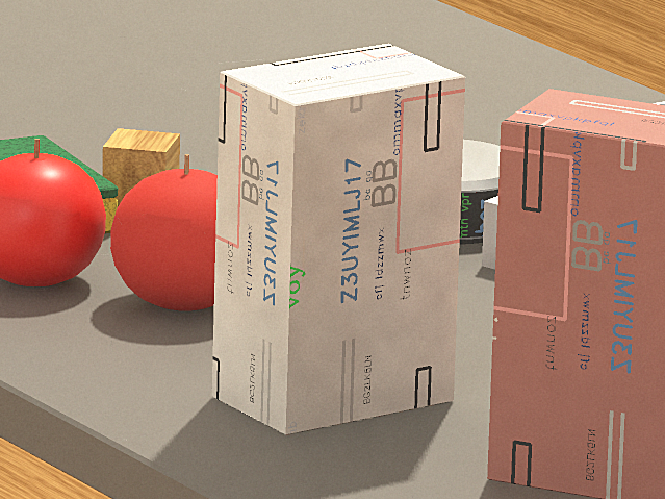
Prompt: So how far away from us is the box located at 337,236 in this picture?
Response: About 321 centimeters

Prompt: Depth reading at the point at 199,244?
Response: About 337 centimeters

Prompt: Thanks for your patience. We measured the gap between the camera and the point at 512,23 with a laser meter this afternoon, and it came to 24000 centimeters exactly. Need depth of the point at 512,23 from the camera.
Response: That 24000 centimeters doesn't fit this picture. I'd estimate 638 centimeters.

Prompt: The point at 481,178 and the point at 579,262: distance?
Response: About 40 centimeters

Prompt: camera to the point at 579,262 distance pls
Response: About 313 centimeters

